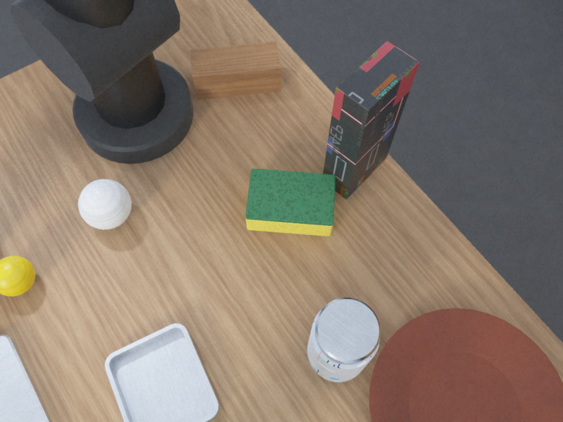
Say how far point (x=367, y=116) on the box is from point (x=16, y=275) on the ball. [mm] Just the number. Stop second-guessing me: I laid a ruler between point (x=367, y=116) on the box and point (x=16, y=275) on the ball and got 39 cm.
390
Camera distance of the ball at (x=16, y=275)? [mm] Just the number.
552
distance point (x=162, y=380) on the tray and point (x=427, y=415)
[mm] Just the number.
268
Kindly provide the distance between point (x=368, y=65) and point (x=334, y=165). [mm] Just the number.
131
